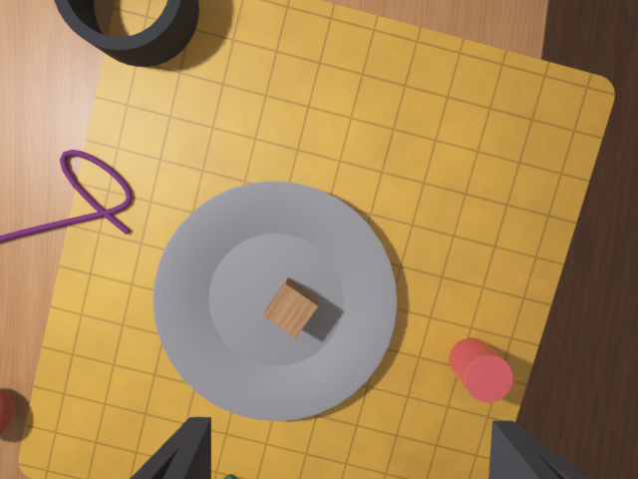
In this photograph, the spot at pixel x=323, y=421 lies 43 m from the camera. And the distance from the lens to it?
Roughly 42.9 cm. The 43 m figure must have the wrong number or unit.
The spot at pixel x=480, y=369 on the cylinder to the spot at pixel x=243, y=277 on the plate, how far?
20.2 cm
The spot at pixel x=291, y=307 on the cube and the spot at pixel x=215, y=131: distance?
15.8 cm
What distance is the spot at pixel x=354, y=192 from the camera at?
41.1 cm
